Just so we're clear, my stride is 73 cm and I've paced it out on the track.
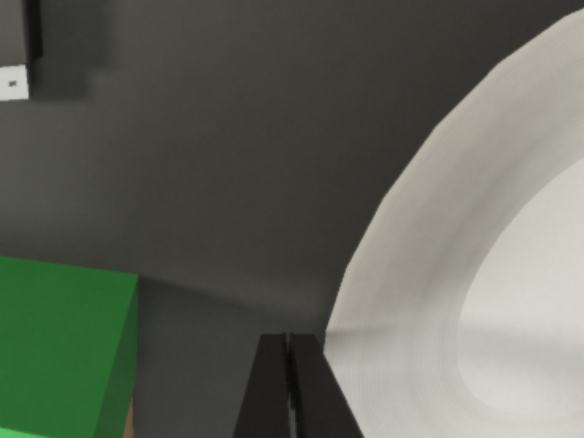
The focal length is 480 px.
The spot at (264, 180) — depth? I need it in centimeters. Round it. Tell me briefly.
Close to 13 cm.
